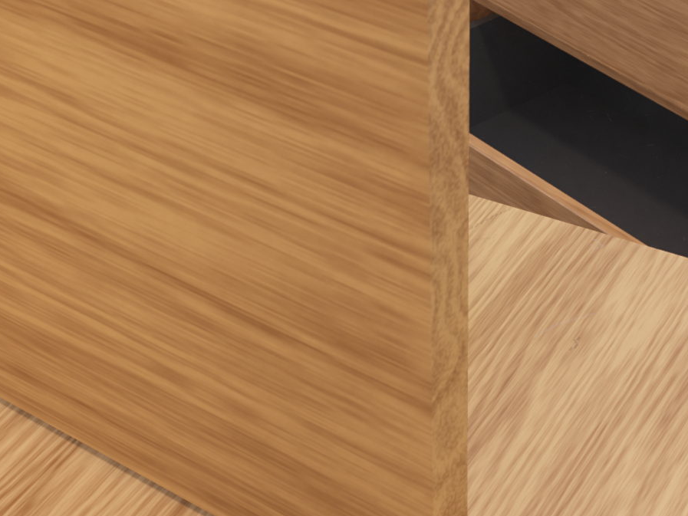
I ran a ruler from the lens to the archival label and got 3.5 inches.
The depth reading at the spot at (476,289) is 21.8 inches.
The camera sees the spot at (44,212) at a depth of 17.8 inches.
